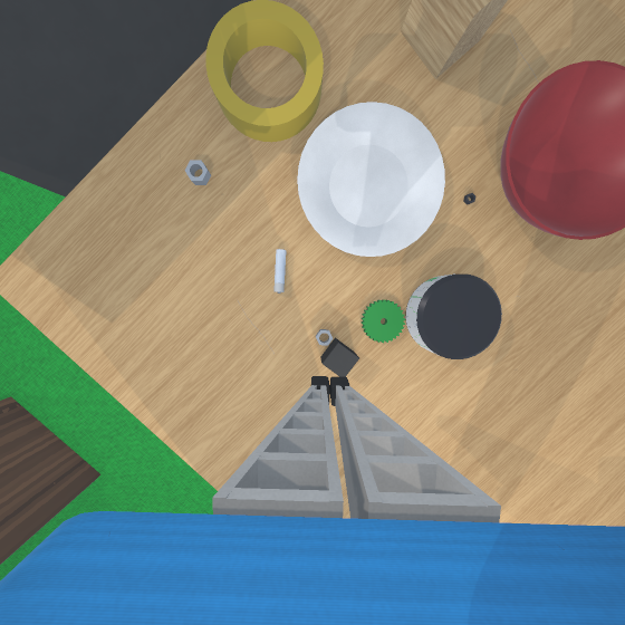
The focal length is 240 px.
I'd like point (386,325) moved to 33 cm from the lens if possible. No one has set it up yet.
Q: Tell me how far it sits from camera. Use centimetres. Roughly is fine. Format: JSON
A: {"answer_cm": 26}
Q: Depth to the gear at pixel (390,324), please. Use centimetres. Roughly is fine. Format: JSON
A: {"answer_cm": 26}
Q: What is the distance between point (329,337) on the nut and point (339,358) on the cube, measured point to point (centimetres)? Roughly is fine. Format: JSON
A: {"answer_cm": 3}
